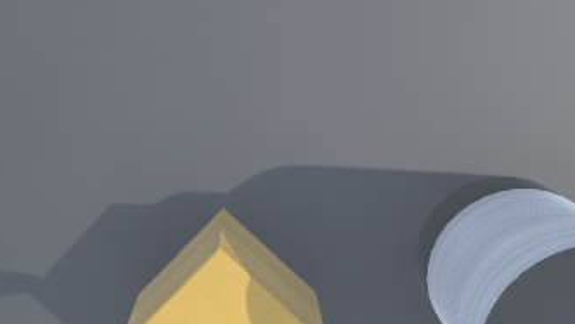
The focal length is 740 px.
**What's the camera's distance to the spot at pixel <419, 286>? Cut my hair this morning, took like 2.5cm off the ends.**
about 22cm

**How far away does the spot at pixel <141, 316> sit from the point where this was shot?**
about 18.7cm

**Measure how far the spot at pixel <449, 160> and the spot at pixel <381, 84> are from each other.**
about 2.9cm

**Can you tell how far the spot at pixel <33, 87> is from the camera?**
about 20.1cm

